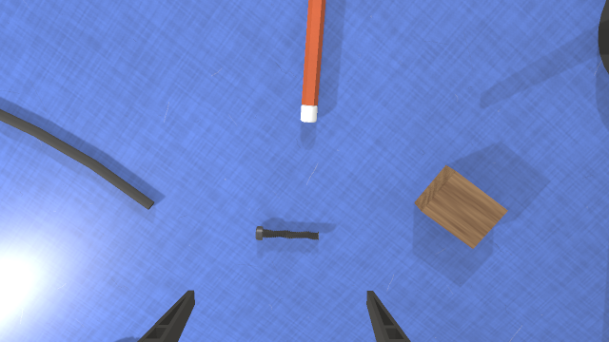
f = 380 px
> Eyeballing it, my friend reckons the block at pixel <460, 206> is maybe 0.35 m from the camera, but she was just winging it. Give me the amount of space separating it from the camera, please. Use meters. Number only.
0.23
